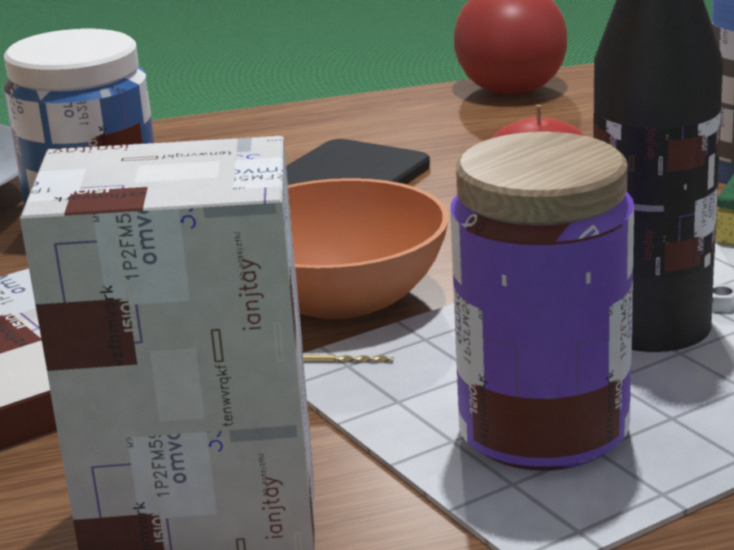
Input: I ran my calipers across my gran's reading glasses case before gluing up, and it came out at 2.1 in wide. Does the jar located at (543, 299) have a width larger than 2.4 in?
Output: yes
